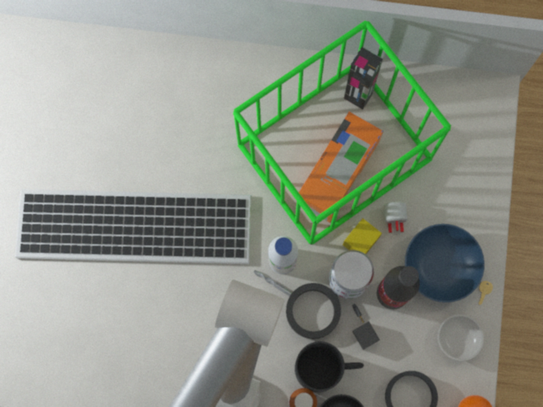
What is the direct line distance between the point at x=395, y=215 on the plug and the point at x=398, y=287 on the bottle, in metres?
about 0.2 m
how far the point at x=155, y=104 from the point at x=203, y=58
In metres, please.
about 0.13 m
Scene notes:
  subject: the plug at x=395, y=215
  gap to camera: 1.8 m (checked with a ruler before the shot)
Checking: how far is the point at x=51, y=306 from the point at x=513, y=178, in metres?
about 1.49 m
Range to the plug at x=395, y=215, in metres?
1.8 m
